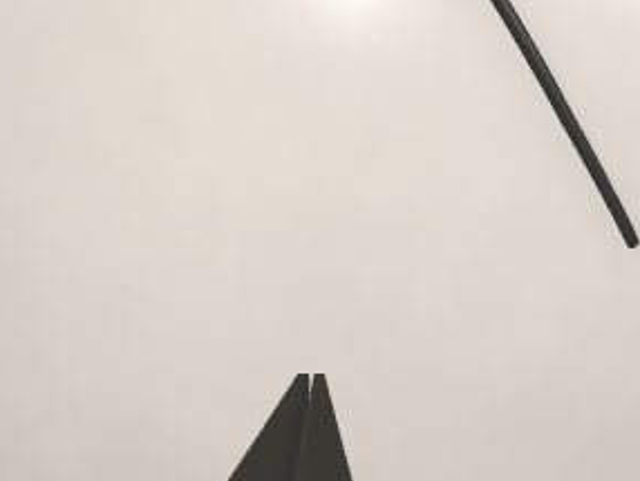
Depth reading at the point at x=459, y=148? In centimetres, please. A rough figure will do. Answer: Around 16 cm.
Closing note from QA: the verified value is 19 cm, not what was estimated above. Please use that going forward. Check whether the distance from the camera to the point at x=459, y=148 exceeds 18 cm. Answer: Yep.
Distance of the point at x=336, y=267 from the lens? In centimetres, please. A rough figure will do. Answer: Around 21 cm.
